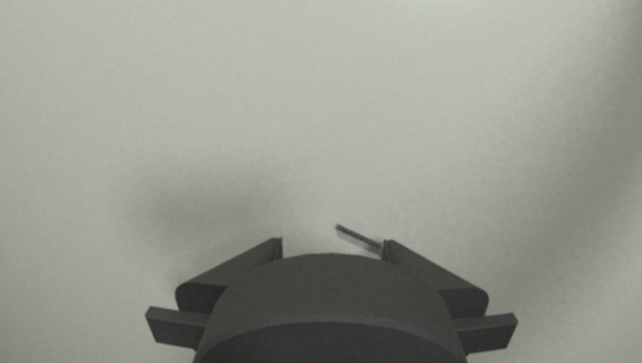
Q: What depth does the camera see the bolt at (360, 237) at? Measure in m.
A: Approximately 0.166 meters.
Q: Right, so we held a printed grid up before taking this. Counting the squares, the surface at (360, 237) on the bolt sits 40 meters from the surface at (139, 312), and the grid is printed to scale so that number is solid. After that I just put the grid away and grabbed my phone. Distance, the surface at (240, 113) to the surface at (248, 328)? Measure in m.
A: Approximately 0.105 meters.
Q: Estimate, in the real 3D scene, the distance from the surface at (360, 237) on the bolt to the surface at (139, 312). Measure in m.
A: I think there's been a mix-up: it looks like 0.165 meters, not 40 meters.
